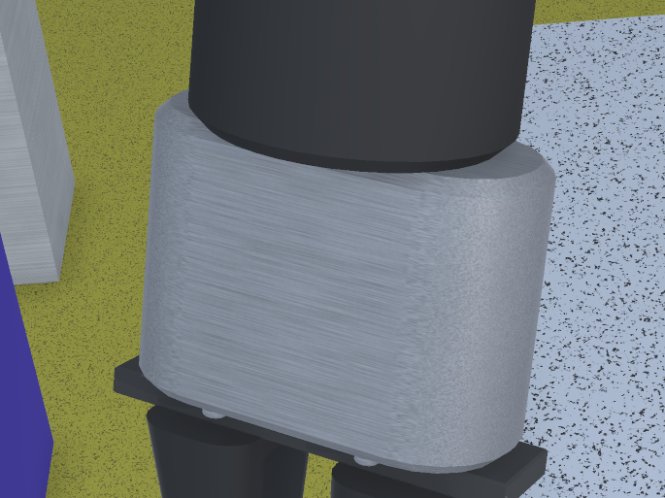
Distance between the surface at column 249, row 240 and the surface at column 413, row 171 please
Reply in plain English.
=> The direct distance between the surface at column 249, row 240 and the surface at column 413, row 171 works out to 38 millimeters.
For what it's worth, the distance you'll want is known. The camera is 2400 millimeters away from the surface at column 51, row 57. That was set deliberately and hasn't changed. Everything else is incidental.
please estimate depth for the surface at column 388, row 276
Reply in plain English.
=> The surface at column 388, row 276 is at a depth of 350 millimeters.
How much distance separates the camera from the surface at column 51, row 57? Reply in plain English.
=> The z-distance from the camera to the surface at column 51, row 57 is 2400 millimeters.
